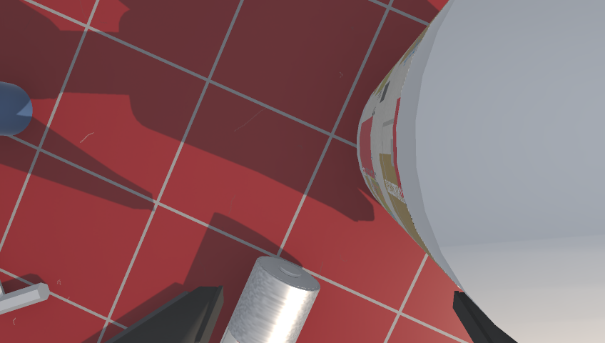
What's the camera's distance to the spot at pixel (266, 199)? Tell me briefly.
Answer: 17.4 centimeters or so.
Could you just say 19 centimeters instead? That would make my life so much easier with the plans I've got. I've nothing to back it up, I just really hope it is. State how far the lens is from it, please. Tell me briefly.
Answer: Roughly 17.4 centimeters from the viewpoint.
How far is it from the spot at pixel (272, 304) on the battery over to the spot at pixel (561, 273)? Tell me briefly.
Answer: Just about 11.6 centimeters.
